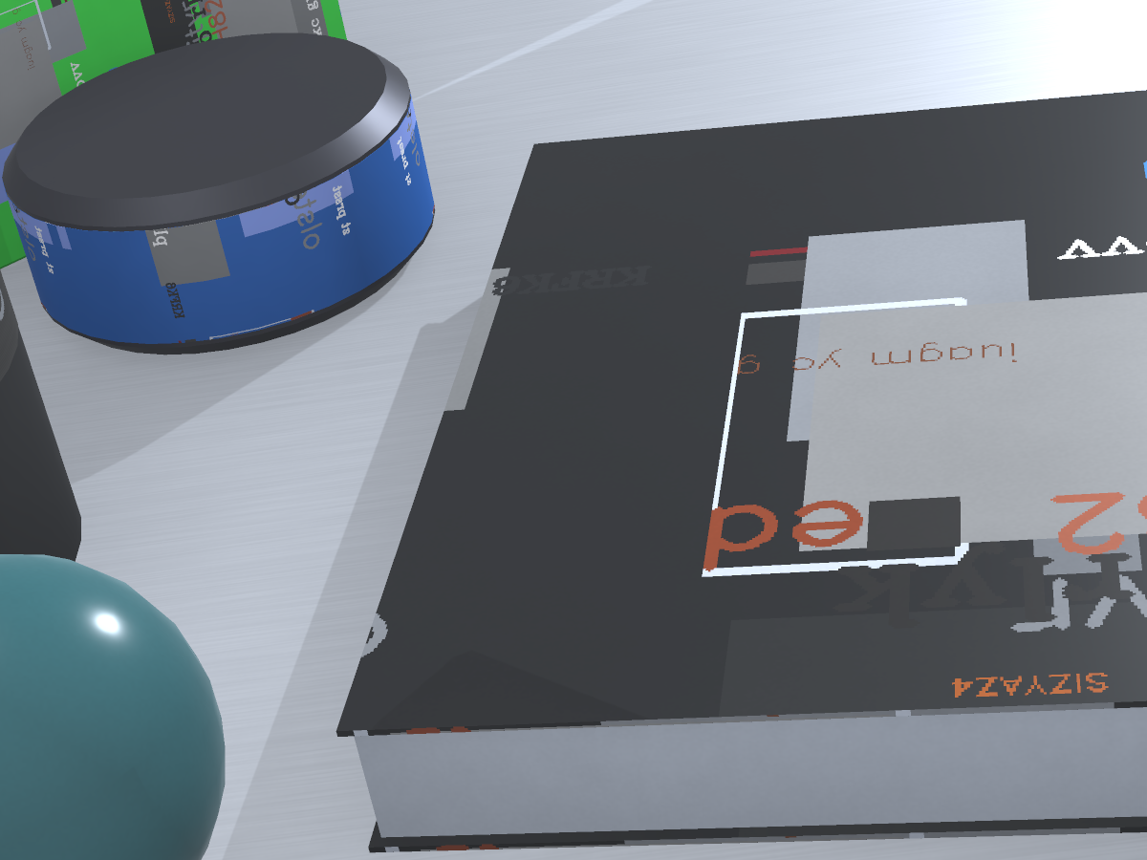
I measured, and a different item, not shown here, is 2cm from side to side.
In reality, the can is 8.2cm wide.
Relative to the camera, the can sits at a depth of 44.5cm.
